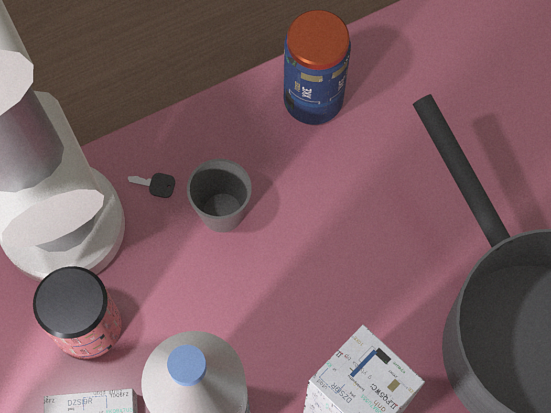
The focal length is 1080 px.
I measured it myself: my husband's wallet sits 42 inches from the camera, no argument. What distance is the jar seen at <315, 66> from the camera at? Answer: The z-distance from the camera to the jar seen at <315, 66> is 44 inches.
